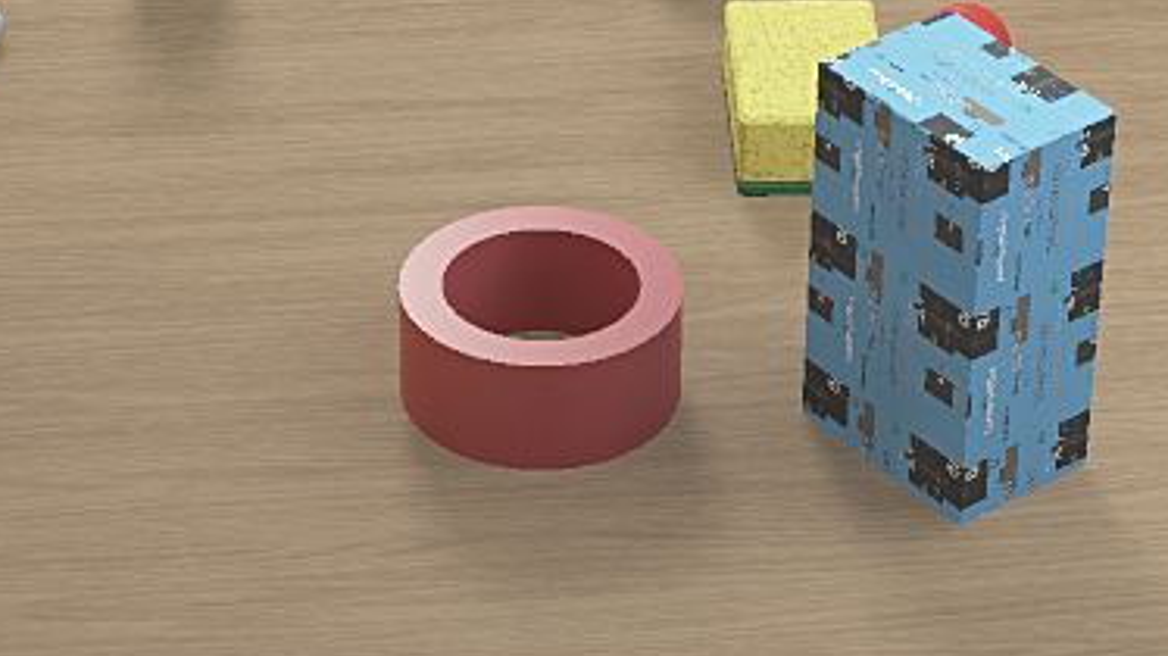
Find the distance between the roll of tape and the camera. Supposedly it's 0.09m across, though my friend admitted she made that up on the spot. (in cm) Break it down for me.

Real size ≈ 10.4 cm
Edge pixels: (401, 338), (679, 338)
Size in pixels = 679 − 401 = 278 px
Focal length ≈ 4690 px
Depth = focal length × real size / size in pixels = 4690 × 10.4 / 278 = 175.5 cm
